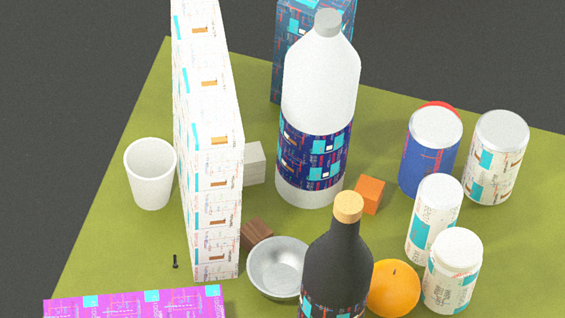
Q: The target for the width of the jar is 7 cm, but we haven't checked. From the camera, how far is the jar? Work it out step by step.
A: Real size: about 6.0 cm
Opposite edges: (427, 262), (476, 278)
Size in the image = sqrt((476 - 427)^2 + (278 - 262)^2) = 52 px
Focal length: about 1400 px
Distance = focal length * real size / size in the image = 1400 * 6.0 / 52 = 161.5 cm
